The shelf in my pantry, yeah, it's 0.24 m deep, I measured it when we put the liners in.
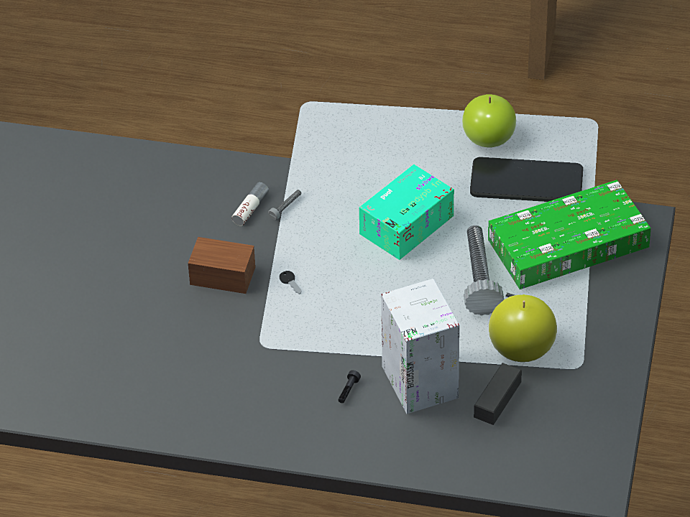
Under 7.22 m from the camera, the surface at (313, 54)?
yes
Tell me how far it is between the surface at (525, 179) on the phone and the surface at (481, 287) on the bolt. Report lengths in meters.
0.23
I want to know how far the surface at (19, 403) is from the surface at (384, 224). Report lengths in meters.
0.5
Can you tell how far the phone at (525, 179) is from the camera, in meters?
3.29
